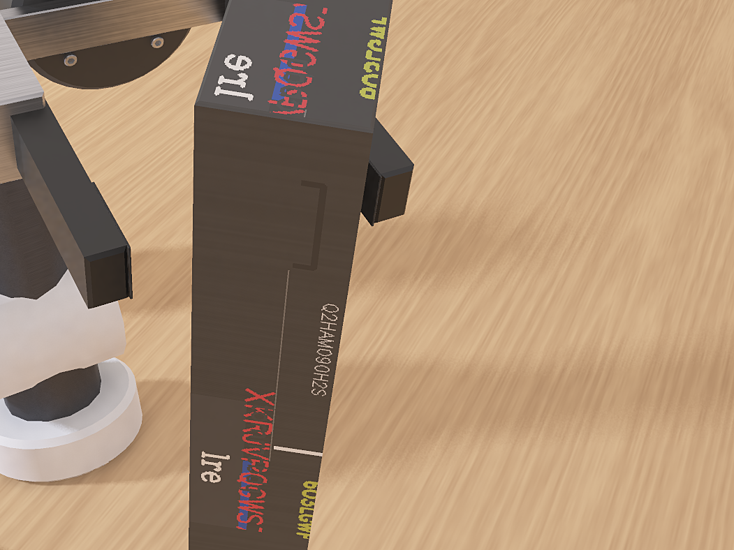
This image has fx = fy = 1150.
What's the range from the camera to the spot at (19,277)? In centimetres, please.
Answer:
The z-distance from the camera to the spot at (19,277) is 69.7 centimeters.
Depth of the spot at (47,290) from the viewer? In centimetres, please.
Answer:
The range from the camera to the spot at (47,290) is 70.8 centimeters.
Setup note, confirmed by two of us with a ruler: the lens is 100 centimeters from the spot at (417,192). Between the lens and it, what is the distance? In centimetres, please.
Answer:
The scene depth at the spot at (417,192) is 100 centimeters.
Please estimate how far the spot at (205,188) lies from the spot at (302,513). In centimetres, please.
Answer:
The segment joining the spot at (205,188) and the spot at (302,513) has a length of 12.3 centimeters.
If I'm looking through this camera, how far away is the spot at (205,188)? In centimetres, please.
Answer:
Measured from the camera, the spot at (205,188) is 24.2 centimeters away.
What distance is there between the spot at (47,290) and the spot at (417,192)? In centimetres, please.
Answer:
Going straight from the spot at (47,290) to the spot at (417,192) covers 41.5 centimeters.
